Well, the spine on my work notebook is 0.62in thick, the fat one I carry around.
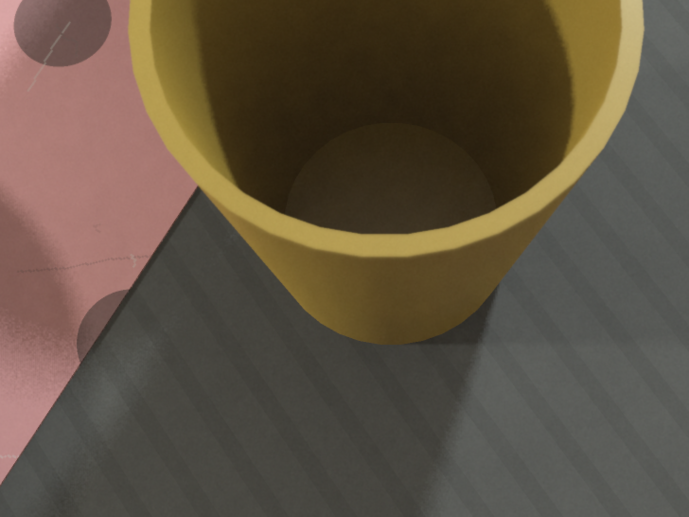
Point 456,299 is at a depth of 9in.
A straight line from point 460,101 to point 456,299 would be 2in long.
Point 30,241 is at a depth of 11in.
